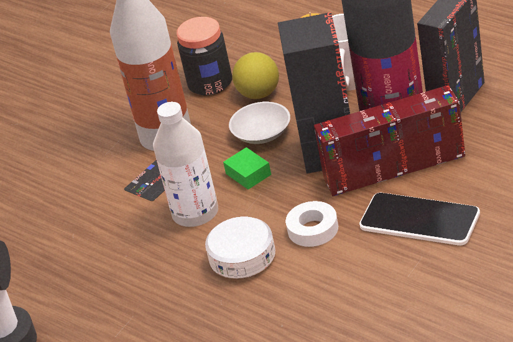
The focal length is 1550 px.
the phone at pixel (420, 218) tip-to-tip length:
0.14 m
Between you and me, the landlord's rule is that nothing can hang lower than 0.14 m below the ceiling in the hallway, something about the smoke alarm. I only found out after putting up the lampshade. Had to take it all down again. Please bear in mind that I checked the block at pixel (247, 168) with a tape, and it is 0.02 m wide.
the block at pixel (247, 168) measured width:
0.02 m
